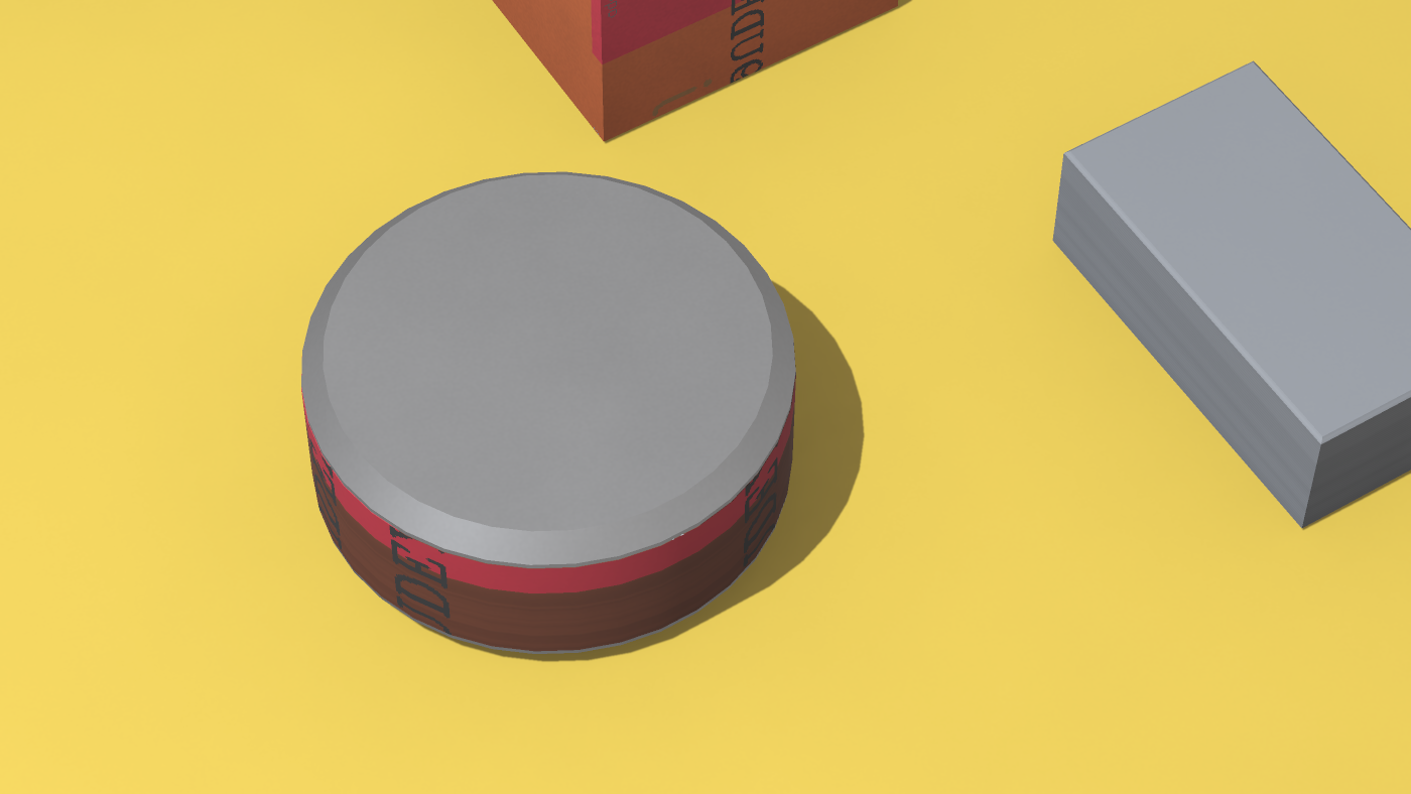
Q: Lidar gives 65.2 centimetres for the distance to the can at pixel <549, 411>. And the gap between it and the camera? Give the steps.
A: Depth ~ 65.2 cm (as stated)
Answer: 65.2 cm
